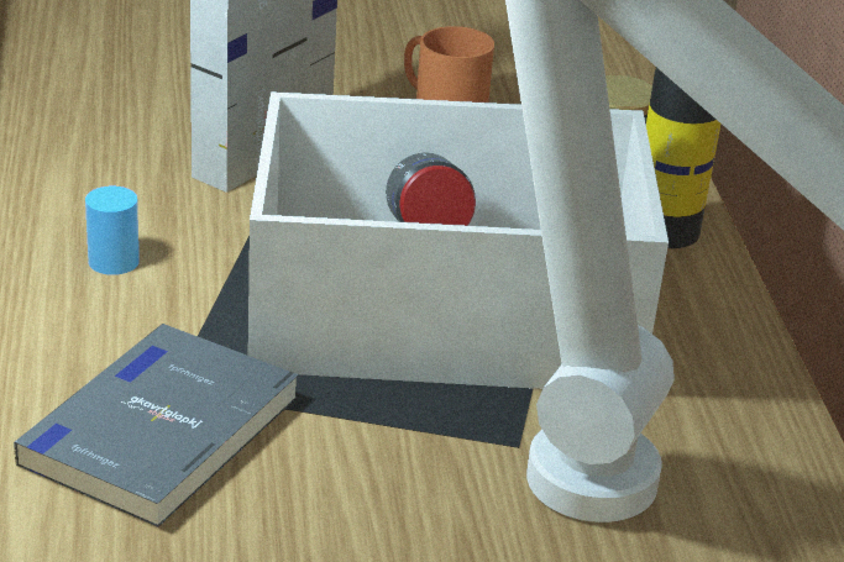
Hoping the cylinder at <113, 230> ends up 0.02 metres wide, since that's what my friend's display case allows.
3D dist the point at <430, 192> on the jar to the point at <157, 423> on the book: 0.36 metres
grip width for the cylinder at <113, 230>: 0.05 metres
